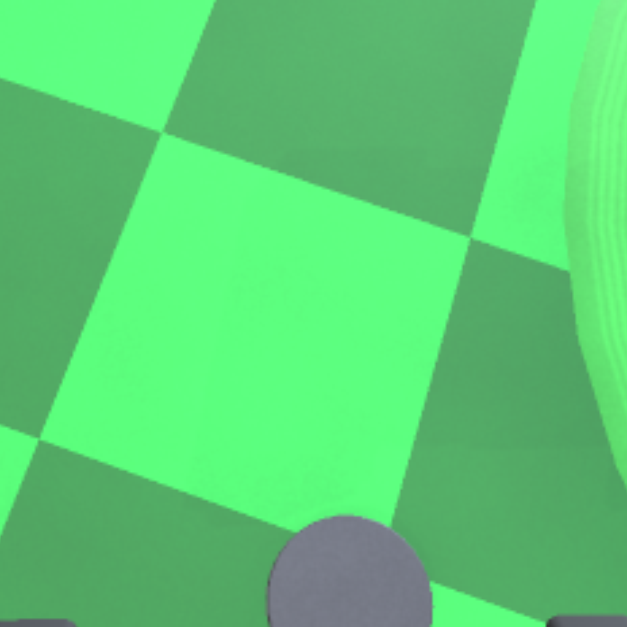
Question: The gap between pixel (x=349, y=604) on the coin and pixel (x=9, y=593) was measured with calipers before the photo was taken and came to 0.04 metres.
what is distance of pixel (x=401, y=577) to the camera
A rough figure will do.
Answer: 0.16 metres

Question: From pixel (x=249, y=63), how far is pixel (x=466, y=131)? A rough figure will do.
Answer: 0.03 metres

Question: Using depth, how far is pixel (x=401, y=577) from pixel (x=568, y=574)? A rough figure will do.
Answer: 0.02 metres

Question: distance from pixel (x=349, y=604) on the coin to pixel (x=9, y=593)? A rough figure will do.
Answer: 0.04 metres

